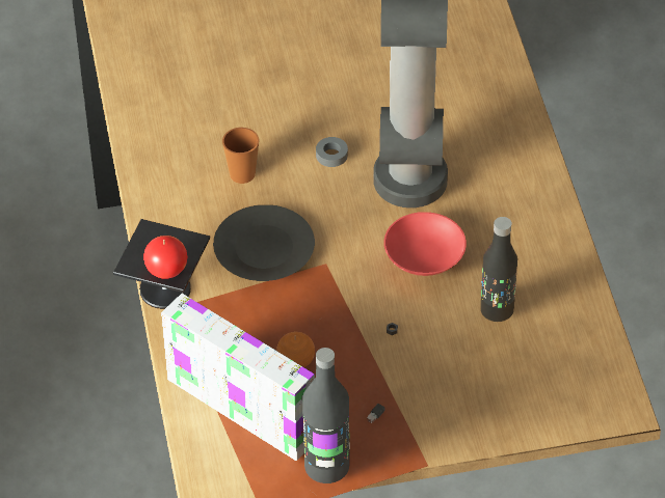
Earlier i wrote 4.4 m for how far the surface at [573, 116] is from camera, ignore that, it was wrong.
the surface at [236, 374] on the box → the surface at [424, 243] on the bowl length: 0.54 m
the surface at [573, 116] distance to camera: 5.95 m
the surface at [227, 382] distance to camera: 4.12 m
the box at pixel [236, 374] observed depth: 4.08 m
